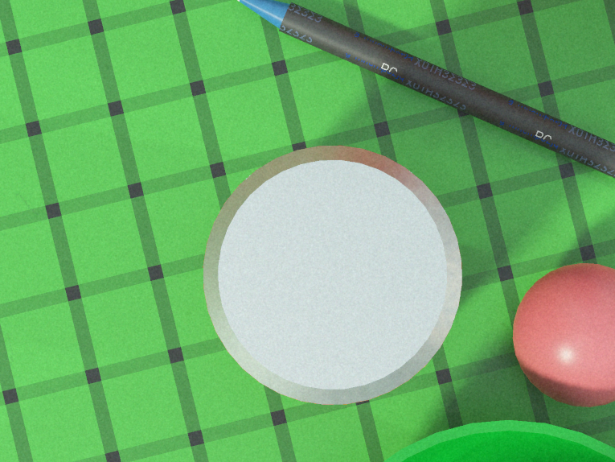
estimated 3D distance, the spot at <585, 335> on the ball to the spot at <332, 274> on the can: 109 mm
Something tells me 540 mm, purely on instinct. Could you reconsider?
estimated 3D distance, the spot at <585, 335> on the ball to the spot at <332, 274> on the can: 109 mm
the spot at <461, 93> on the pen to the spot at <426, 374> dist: 87 mm
